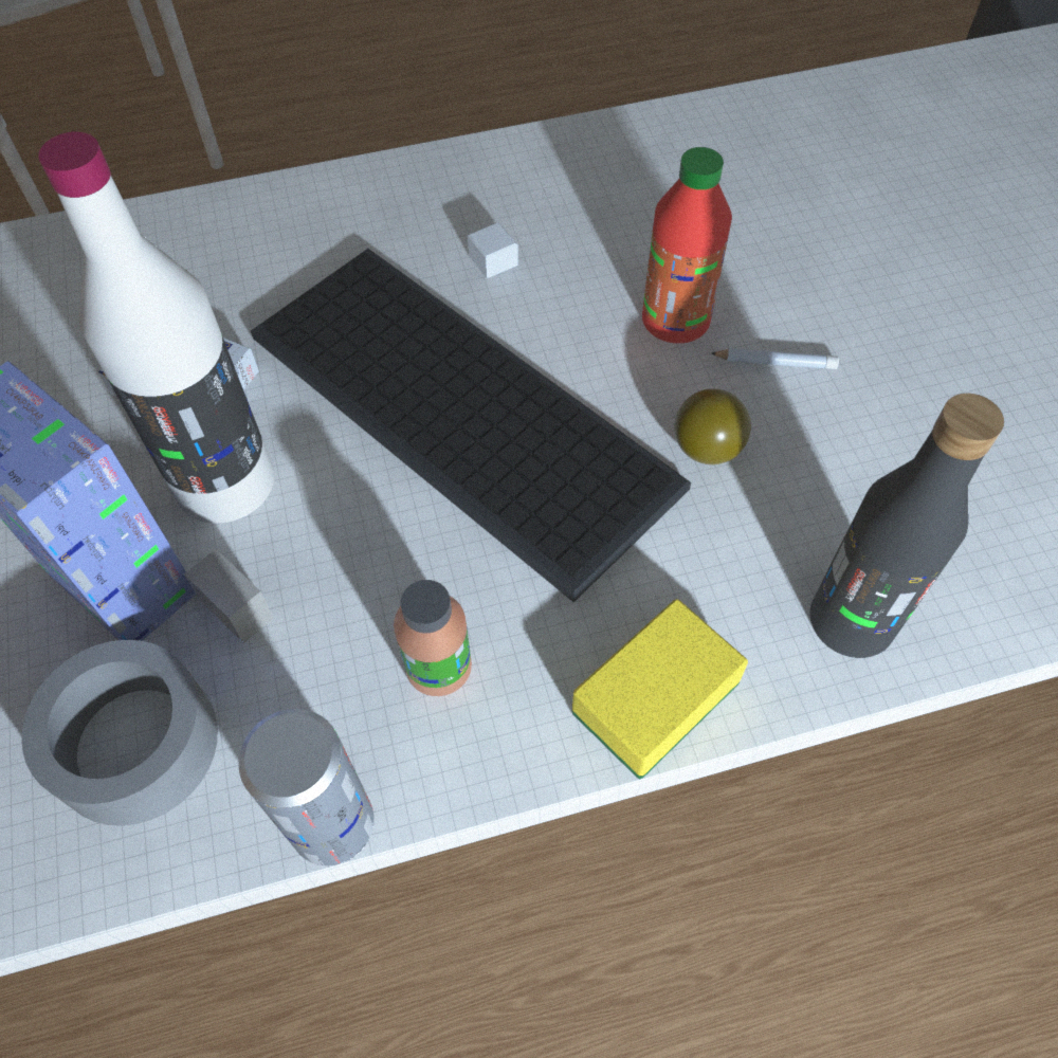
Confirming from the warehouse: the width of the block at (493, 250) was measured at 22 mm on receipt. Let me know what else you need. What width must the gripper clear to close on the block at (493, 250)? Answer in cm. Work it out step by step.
Actual size = 2.2 cm (your figure)
No estimate is needed, so the answer is 2.2 cm.
